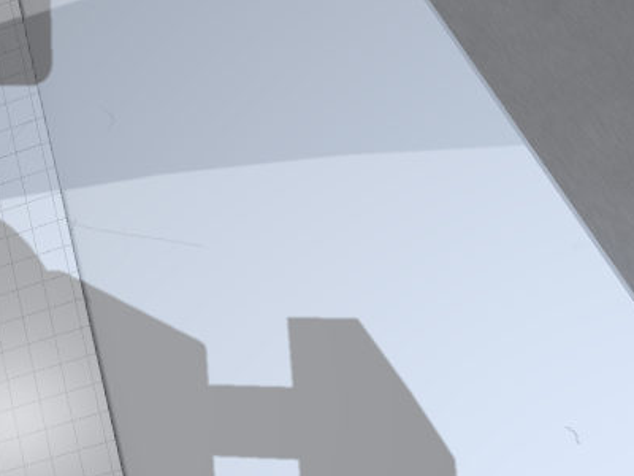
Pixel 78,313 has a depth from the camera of 196 mm.
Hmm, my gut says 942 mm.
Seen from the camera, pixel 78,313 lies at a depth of 196 mm.
